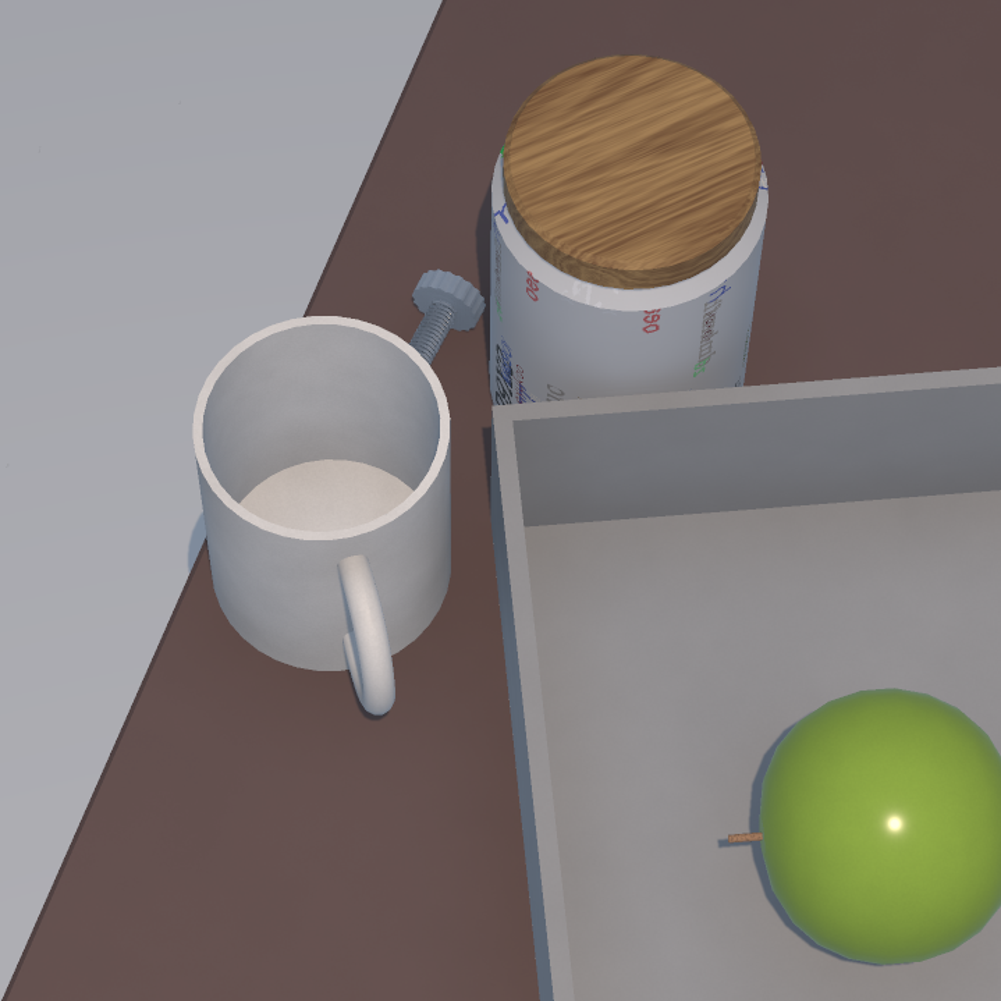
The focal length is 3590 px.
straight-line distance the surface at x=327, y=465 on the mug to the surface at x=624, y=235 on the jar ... 16.4cm
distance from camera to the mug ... 119.3cm
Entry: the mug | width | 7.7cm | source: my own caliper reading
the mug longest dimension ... 11.8cm
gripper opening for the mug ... 7.7cm
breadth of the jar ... 8.3cm
